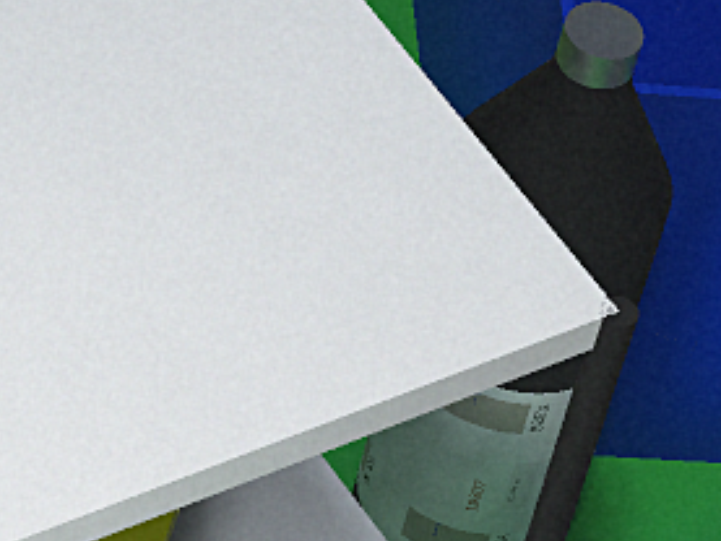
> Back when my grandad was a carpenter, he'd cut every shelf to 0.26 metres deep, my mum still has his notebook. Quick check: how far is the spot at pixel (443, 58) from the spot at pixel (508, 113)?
approximately 0.34 metres
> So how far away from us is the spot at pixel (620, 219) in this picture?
approximately 1.92 metres
